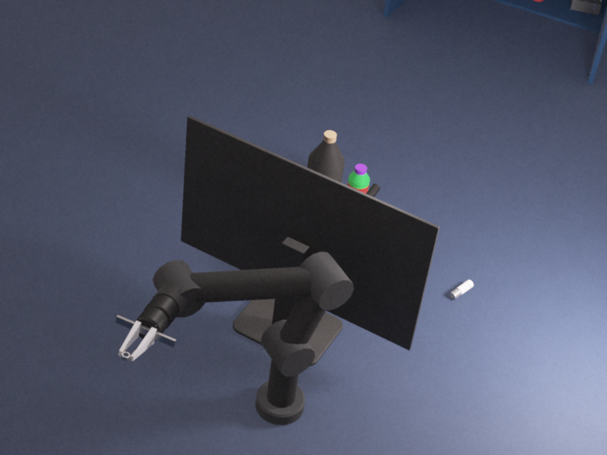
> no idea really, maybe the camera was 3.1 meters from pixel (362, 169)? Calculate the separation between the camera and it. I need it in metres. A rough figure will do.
3.3 meters
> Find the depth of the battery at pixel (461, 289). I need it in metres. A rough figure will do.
3.1 meters
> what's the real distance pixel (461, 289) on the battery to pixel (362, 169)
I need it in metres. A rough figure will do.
0.4 meters
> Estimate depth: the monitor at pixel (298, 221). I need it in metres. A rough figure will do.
2.8 meters
